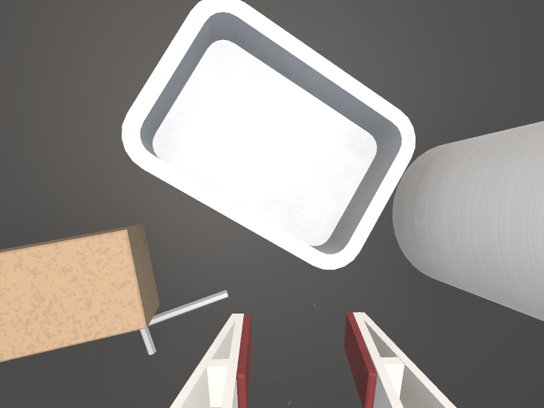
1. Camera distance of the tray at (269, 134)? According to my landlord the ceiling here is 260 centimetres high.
Roughly 16.5 centimetres.
